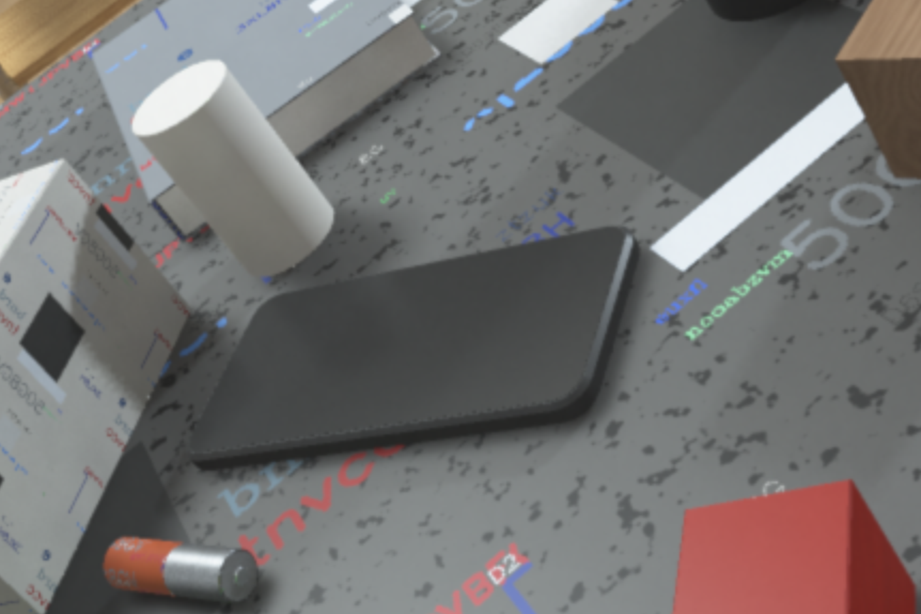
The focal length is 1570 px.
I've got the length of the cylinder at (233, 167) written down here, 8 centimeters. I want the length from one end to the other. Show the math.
Actual size = 8.0 cm (as stated)
No estimate is needed, so the answer is 8.0 cm.
